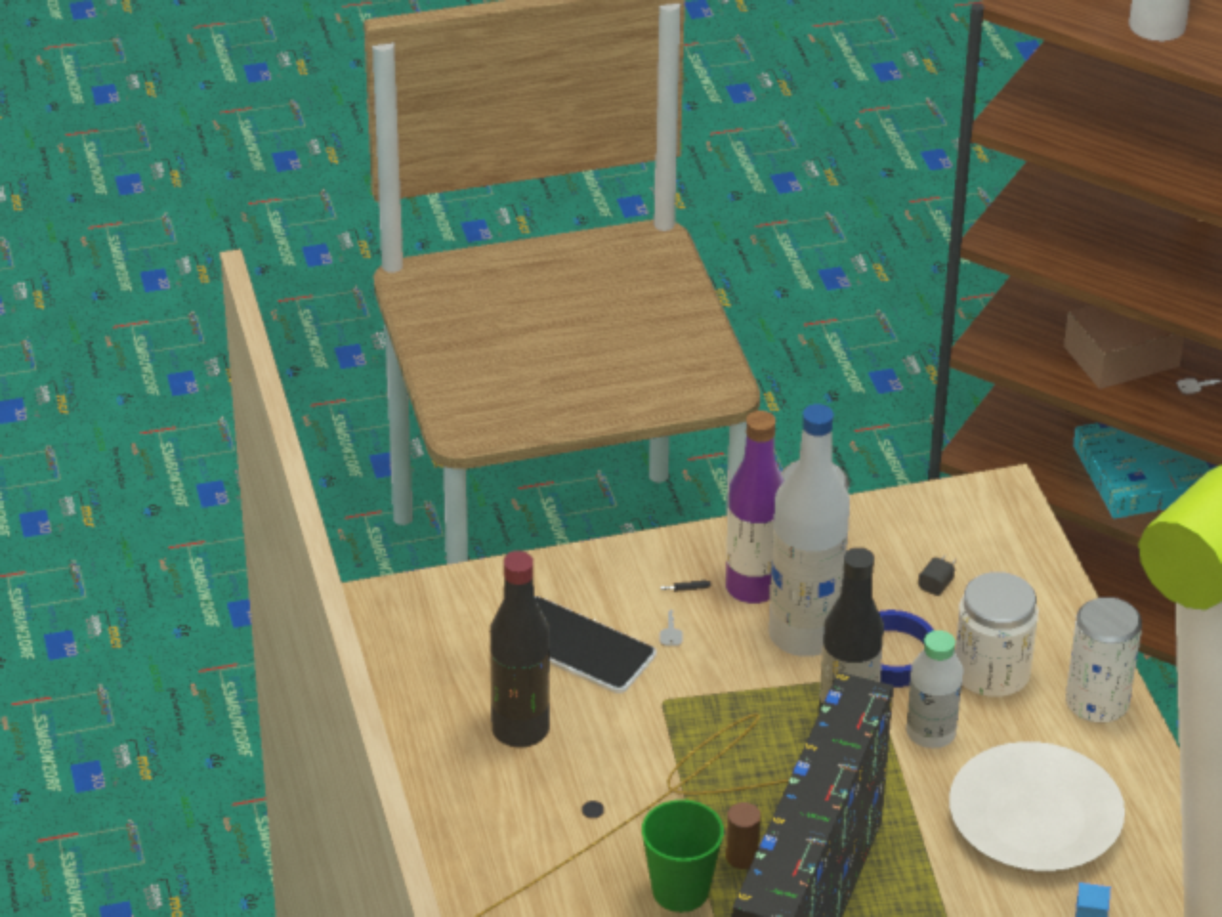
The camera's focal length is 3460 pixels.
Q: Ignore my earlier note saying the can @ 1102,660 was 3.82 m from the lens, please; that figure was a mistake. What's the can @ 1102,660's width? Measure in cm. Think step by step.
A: Distance ≈ 349.5 cm
Edges: (1072, 655), (1135, 664)
Size in the image = sqrt((1135 - 1072)^2 + (664 - 655)^2) = 64 px
Actual size = distance * size in the image / focal length = 349.5 * 64 / 3460 = 6.5 cm
